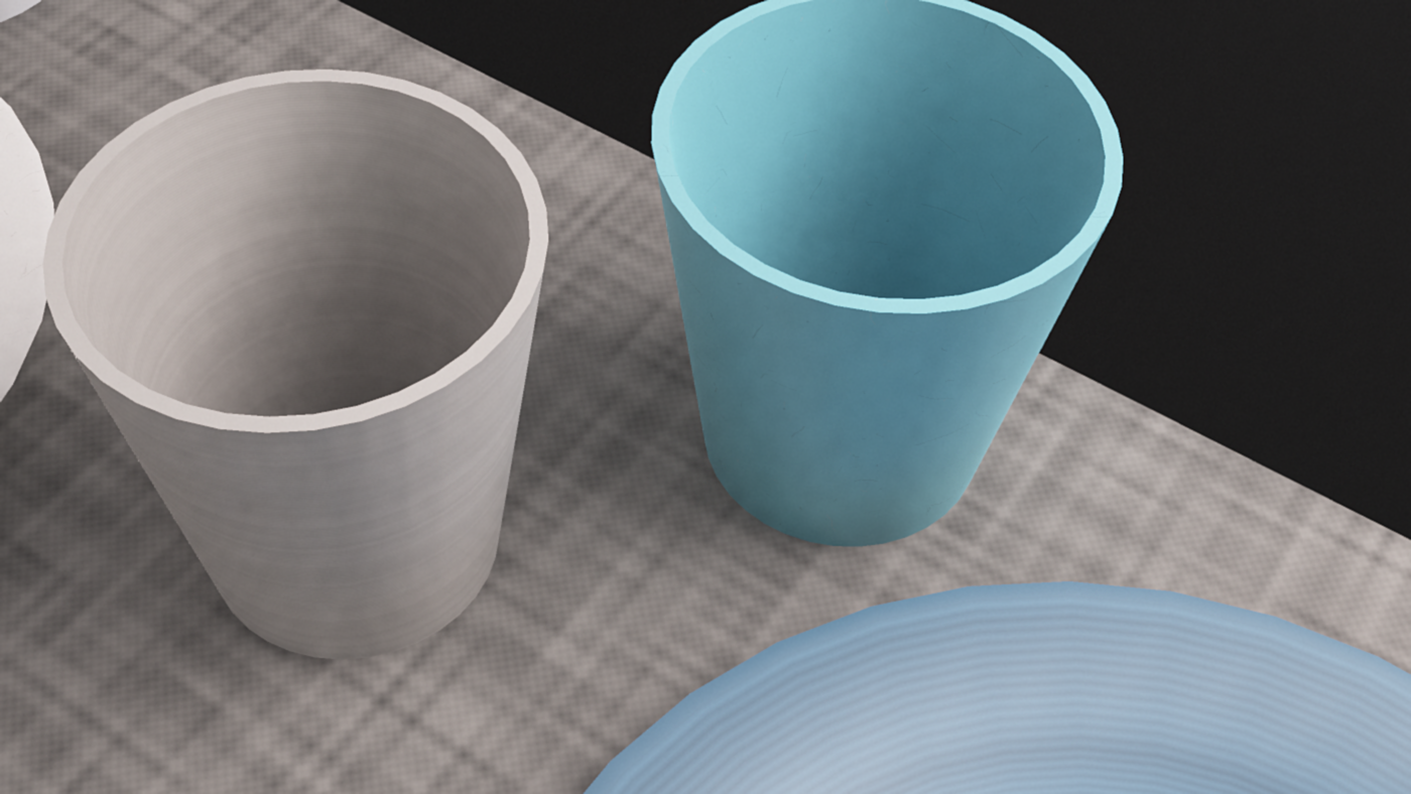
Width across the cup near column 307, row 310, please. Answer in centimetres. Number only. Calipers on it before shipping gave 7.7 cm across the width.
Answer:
7.7
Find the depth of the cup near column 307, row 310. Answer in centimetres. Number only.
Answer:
36.2
